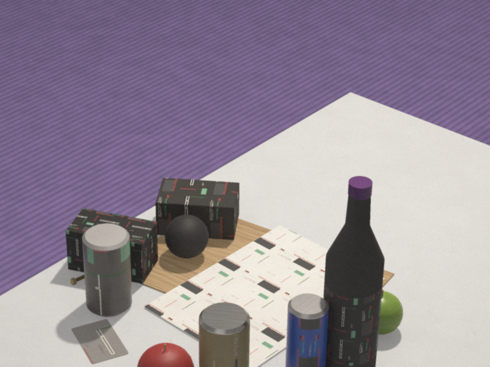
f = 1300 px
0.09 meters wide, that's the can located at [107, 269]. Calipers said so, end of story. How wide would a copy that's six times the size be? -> 0.54 meters
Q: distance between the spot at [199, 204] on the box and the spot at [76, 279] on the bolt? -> 0.31 meters
